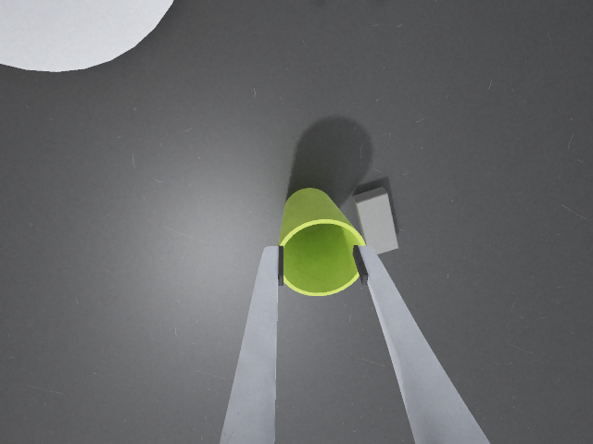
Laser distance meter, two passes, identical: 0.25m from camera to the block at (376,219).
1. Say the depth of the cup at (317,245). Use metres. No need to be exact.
0.25m
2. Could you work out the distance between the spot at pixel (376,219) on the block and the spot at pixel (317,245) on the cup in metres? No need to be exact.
0.05m
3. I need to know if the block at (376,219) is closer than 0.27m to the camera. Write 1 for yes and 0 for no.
1
